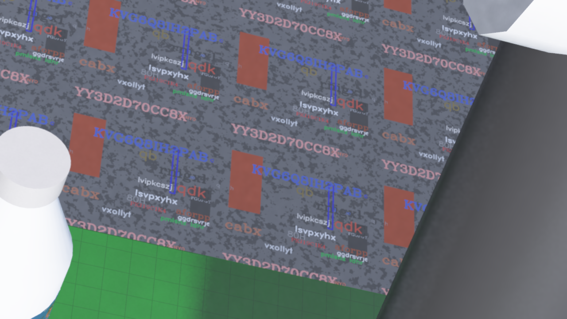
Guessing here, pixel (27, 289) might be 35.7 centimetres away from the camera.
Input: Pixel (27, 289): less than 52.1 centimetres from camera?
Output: no
